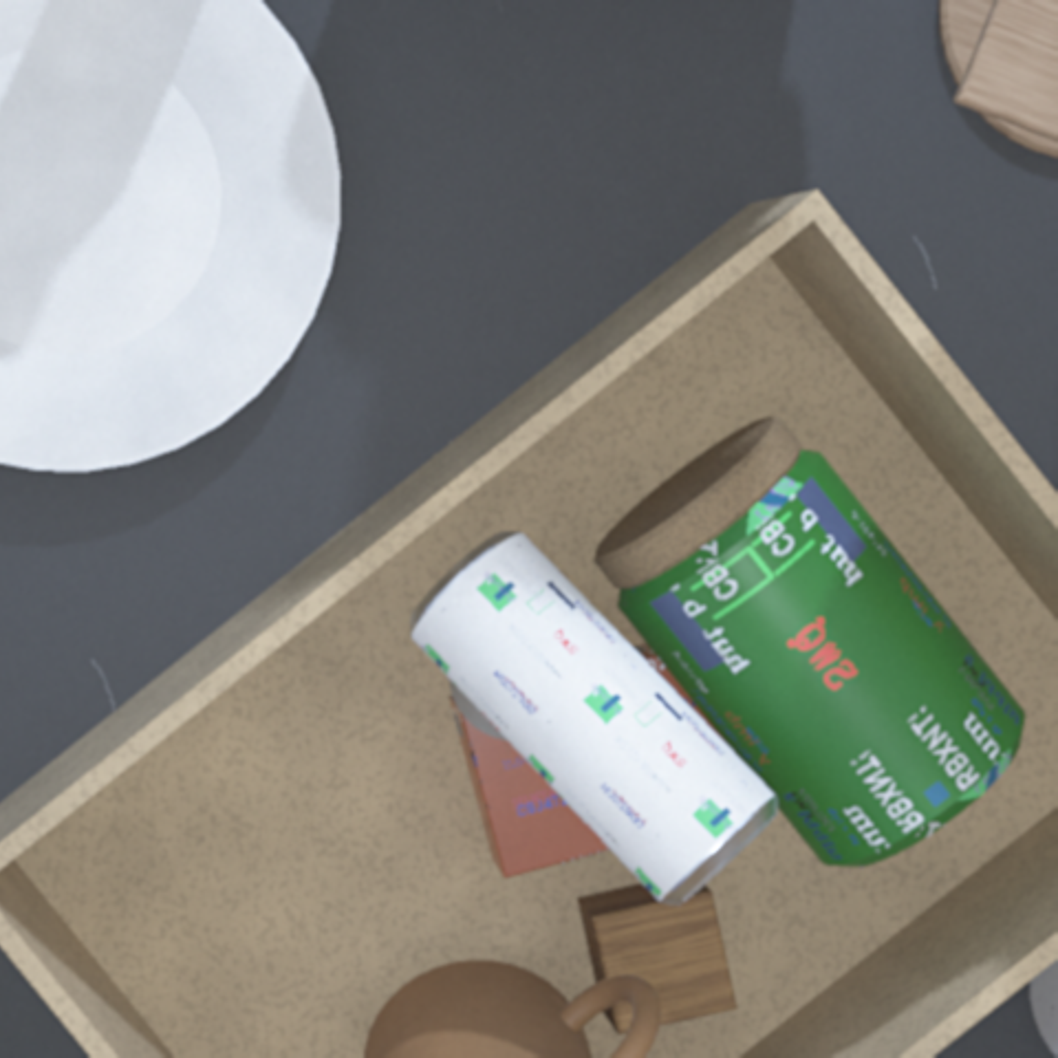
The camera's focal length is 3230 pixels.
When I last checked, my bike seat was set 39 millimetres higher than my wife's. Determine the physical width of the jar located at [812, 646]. 88 millimetres
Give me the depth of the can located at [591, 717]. 1087 millimetres
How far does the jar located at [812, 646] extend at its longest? 154 millimetres
